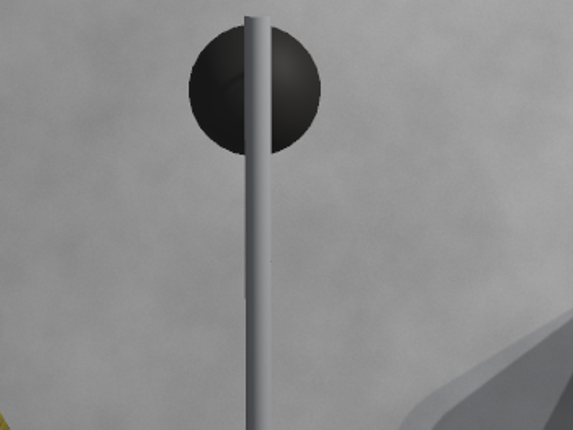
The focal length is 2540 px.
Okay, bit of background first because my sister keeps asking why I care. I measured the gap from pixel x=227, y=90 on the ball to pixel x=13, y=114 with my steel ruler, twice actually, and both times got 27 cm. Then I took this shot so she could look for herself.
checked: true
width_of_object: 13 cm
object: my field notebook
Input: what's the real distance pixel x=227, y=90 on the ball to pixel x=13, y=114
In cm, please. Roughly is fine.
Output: Measured in 3D, the distance from pixel x=227, y=90 on the ball to pixel x=13, y=114 is 27 cm.
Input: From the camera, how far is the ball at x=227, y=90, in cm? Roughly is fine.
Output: The camera sees the ball at x=227, y=90 at a depth of 66 cm.
